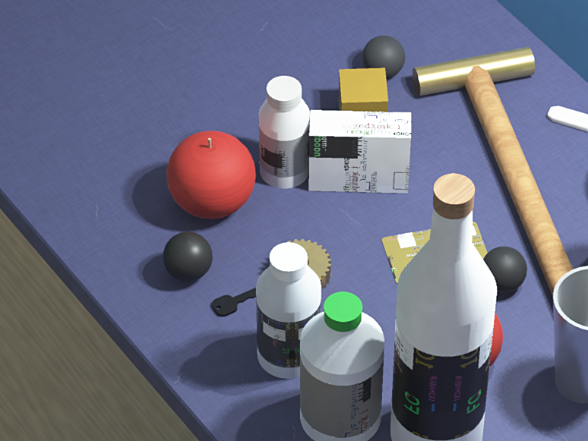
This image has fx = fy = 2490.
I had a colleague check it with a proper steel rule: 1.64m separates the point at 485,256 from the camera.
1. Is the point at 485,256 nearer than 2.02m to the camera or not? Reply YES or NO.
YES
